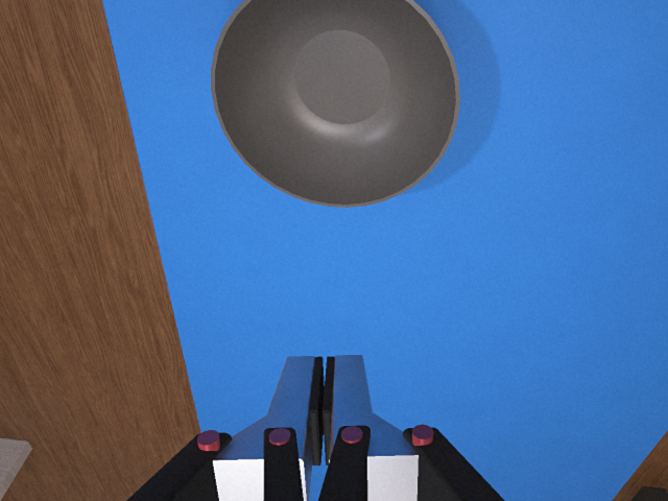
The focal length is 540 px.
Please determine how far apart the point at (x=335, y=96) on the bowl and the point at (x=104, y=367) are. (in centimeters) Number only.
187

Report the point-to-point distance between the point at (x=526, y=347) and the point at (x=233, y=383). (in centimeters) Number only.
37.5

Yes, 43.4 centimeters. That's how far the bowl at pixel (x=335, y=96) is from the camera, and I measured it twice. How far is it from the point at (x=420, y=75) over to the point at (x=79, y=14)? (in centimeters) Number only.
105.3

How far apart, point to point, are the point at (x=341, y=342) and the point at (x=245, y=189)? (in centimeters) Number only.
22.7

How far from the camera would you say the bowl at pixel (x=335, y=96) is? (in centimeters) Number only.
43.4

